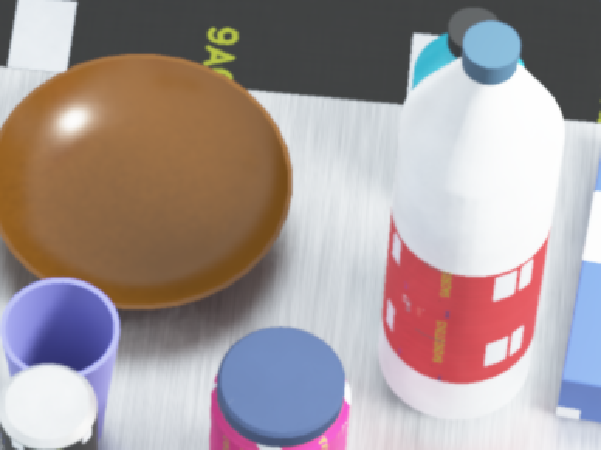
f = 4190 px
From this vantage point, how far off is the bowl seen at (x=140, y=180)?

Roughly 248 cm.

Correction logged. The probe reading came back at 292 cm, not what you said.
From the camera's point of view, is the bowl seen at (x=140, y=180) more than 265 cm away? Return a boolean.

True

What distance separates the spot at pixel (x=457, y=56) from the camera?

Roughly 278 cm.

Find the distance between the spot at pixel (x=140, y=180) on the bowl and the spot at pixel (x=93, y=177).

Roughly 3 cm.

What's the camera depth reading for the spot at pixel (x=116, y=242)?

Roughly 289 cm.

